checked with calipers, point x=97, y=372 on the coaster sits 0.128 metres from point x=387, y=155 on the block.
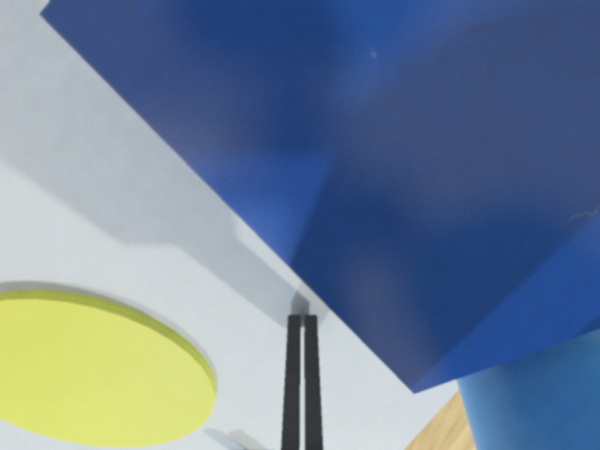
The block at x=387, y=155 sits 0.043 metres from the camera.
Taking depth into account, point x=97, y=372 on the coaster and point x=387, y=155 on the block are 0.128 metres apart.
